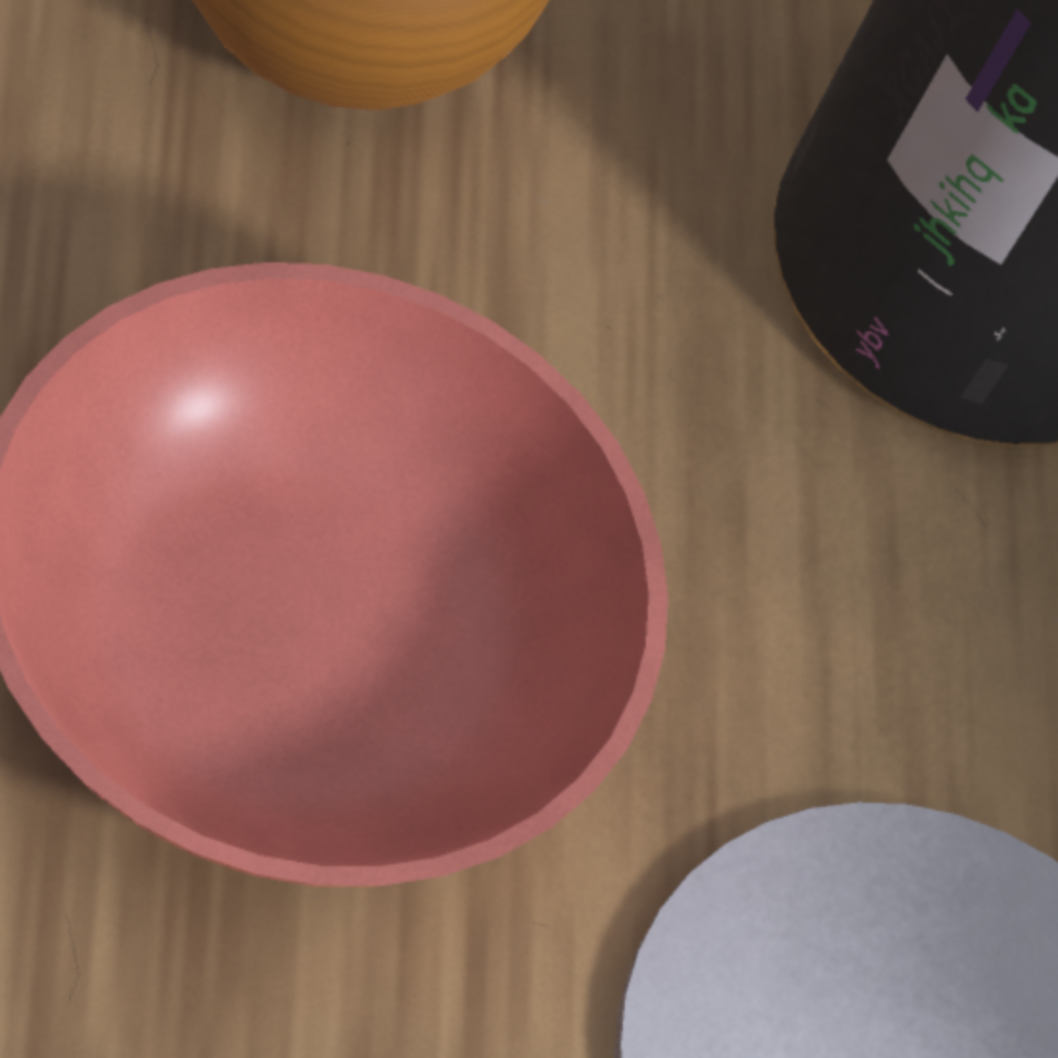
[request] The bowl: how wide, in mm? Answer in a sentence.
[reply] The width across the bowl works out to 106 mm.
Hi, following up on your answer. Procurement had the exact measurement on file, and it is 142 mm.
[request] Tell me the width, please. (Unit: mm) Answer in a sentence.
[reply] For the bowl, the width is 142 mm.
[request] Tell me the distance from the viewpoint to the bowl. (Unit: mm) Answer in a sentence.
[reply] In camera coordinates, the bowl has a depth of 767 mm.
